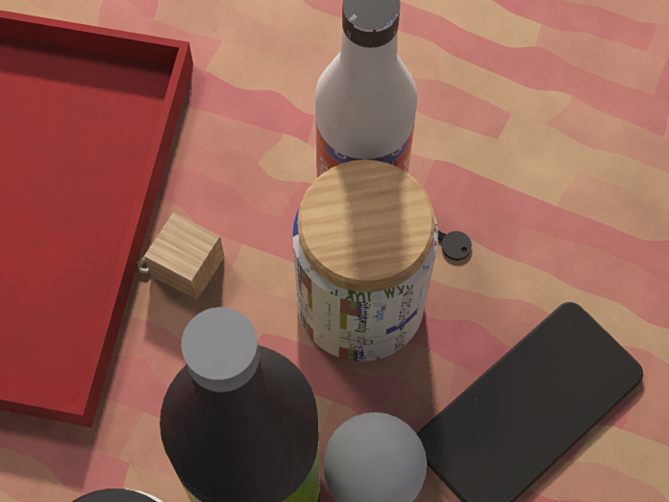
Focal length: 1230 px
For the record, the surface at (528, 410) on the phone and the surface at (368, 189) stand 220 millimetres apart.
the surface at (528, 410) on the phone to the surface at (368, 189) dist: 220 millimetres
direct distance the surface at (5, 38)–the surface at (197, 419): 522 millimetres
